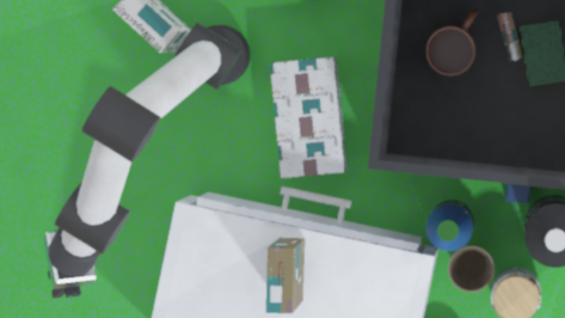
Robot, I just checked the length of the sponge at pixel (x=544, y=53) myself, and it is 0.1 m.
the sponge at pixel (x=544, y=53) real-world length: 0.1 m
